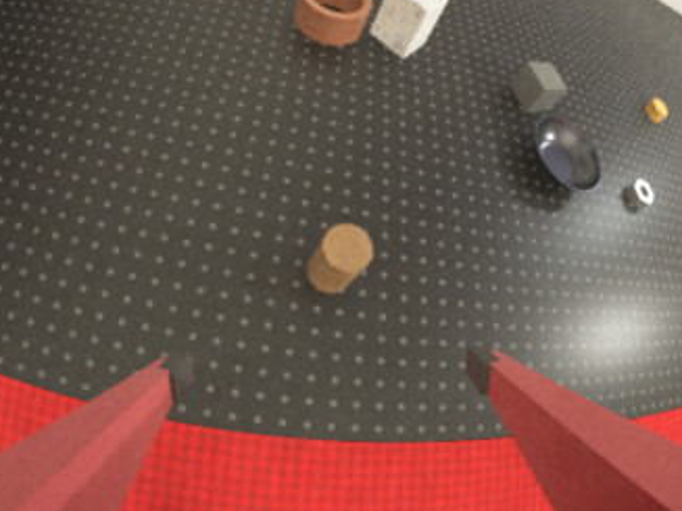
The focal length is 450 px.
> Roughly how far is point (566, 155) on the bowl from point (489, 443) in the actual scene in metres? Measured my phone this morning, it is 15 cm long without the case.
Around 0.893 m
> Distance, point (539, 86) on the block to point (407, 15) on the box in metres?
Around 0.216 m
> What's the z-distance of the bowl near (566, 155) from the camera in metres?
Around 0.59 m
